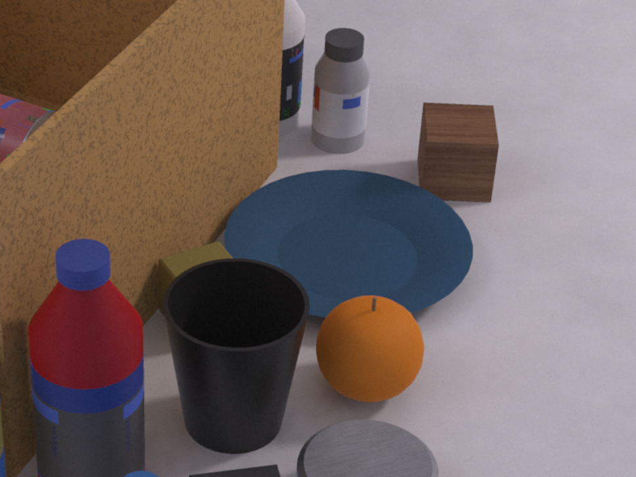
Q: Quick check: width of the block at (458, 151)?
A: Around 5.9cm across.
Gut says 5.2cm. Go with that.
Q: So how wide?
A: It measures about 5.9cm.
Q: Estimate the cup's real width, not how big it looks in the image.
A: roughly 7.9cm
